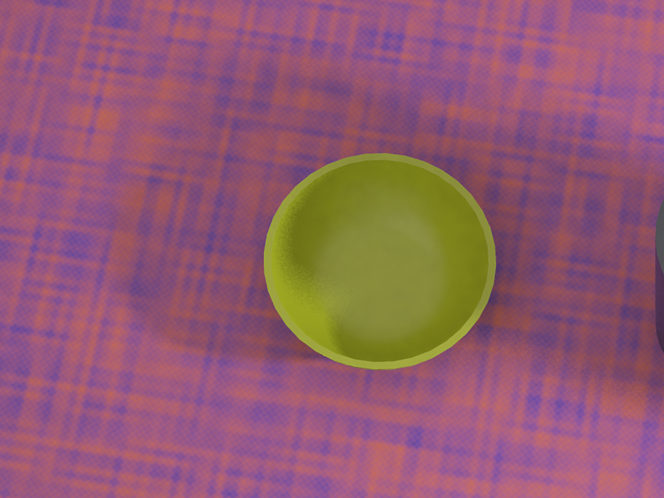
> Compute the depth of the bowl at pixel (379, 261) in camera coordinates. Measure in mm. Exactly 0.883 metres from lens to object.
883mm
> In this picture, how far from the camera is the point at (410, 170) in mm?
874mm
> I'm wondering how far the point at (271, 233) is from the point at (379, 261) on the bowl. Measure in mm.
49mm
